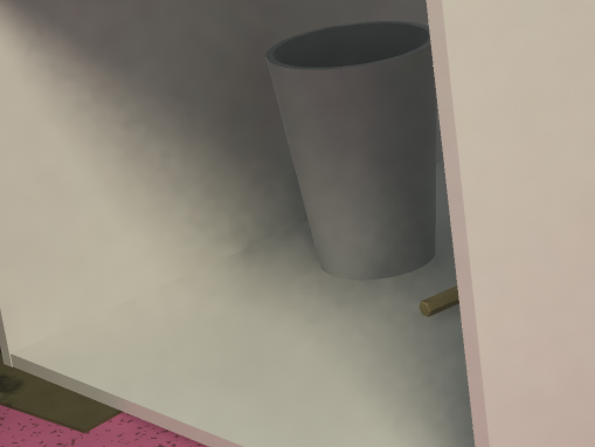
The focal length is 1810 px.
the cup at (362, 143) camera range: 72.6cm
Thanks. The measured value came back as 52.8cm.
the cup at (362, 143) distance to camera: 52.8cm
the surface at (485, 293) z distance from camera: 37.6cm
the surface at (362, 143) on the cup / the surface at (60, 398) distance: 11.4cm
